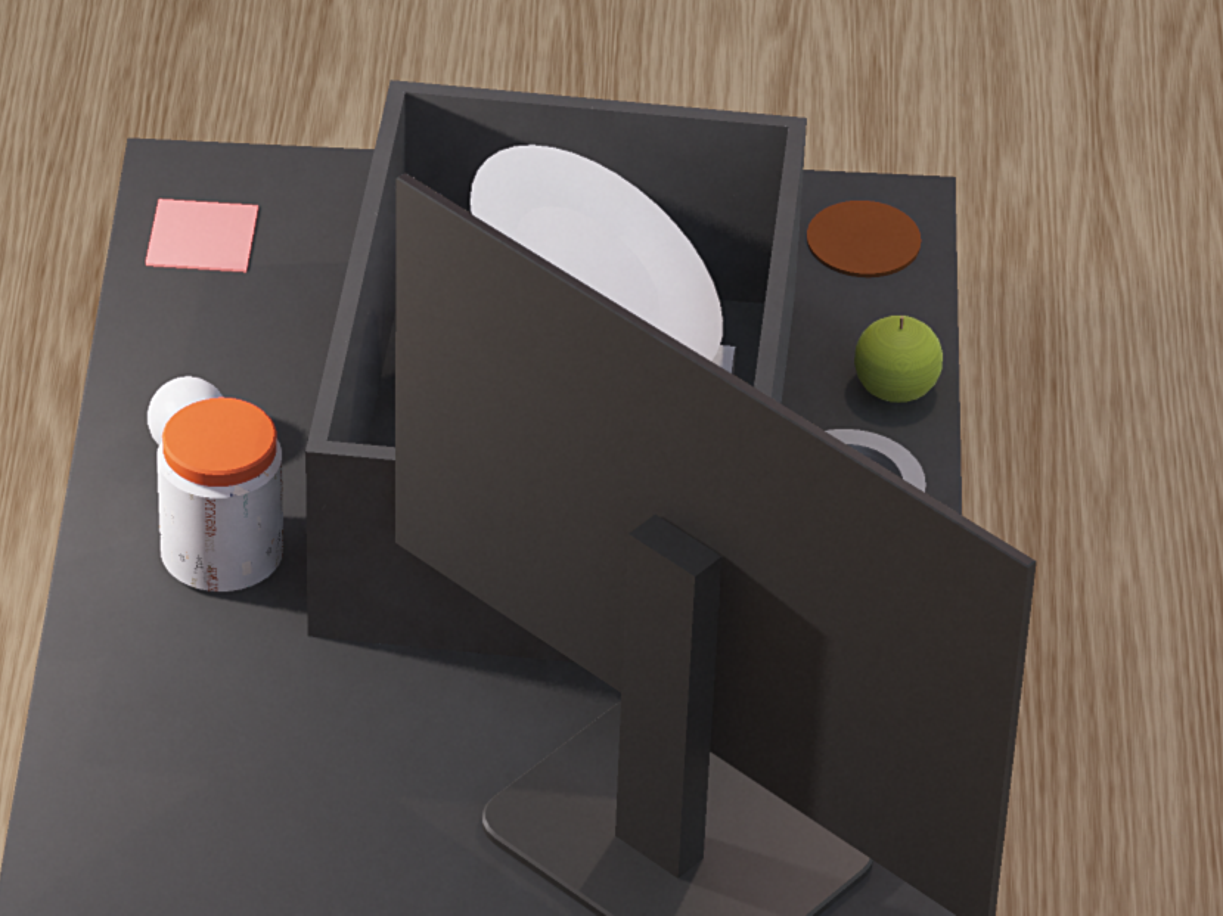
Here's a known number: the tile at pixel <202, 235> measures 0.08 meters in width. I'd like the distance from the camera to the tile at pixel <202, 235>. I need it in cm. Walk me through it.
Real span ≈ 8.0 cm (given)
Edges: (152, 232), (251, 238)
Apparent span = √((251 - 152)² + (238 - 232)²) = 99 px
Focal length ≈ 5170 px
Depth = focal length × real span / apparent span = 5170 × 8.0 / 99 = 417.8 cm
